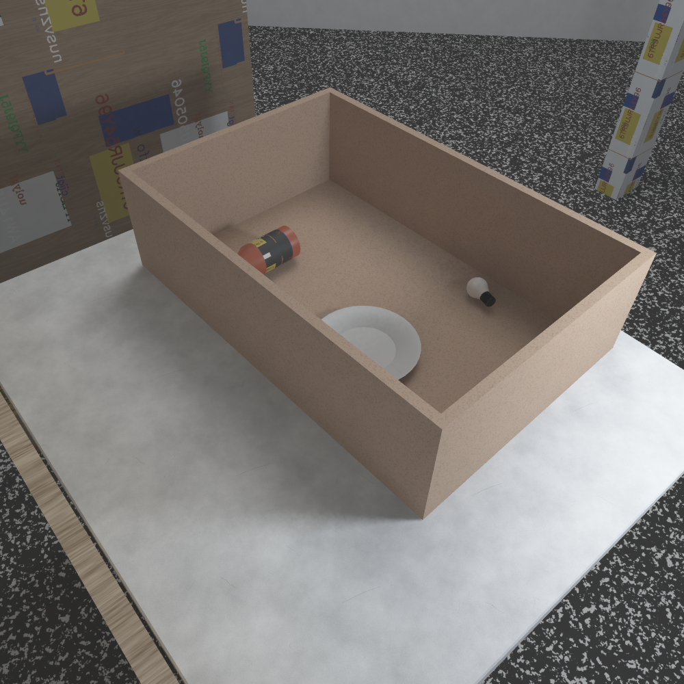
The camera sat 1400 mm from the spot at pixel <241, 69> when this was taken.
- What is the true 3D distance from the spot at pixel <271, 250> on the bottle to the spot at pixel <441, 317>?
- roughly 275 mm
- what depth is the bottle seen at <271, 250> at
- roughly 989 mm
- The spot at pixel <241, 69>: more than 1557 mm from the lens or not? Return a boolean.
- false
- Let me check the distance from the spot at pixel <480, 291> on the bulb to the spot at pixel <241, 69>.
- roughly 793 mm
